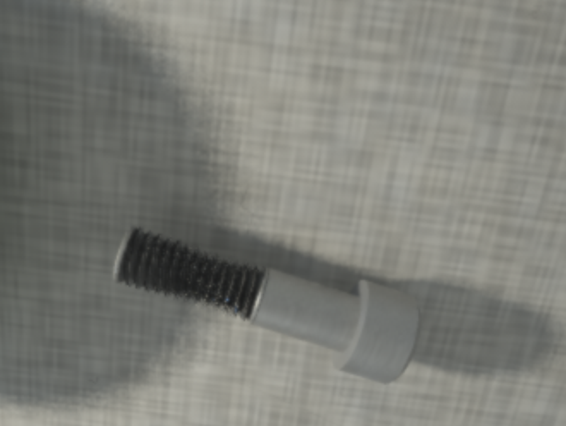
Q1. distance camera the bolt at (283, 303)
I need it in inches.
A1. Roughly 6.3 inches from the viewpoint.

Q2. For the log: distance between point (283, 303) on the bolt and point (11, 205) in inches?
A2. 3.9 inches

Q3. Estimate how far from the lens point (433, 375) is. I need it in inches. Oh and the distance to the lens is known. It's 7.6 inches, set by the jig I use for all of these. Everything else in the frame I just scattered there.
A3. From what you told me, 7.6 inches.

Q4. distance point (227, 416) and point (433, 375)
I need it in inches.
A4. It comes to 3.1 inches.

